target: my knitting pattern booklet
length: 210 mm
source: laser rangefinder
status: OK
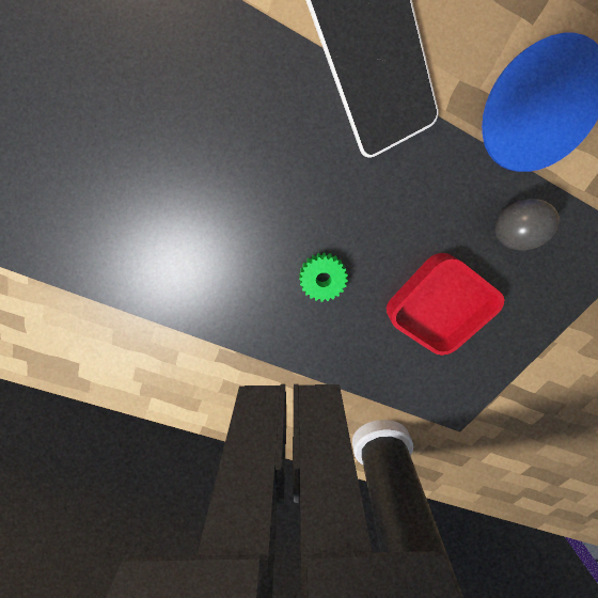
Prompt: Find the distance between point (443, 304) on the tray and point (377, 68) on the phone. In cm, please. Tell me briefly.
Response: ~24.7cm

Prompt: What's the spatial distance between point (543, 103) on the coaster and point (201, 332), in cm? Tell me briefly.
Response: Close to 41.6cm.

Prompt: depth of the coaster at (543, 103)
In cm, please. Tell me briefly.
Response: About 24.5cm from the camera.

